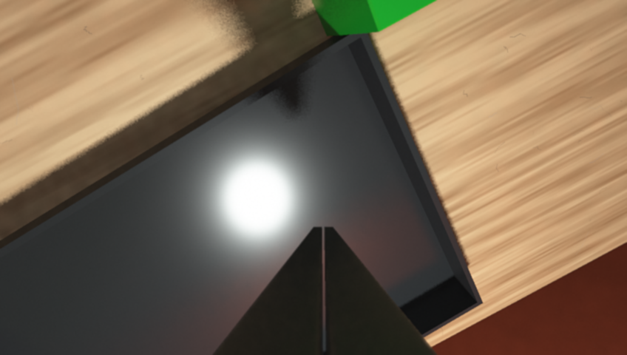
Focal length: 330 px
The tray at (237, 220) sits 19 cm from the camera.
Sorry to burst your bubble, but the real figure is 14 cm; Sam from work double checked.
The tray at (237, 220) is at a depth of 14 cm.
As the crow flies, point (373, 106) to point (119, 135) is 10 cm.
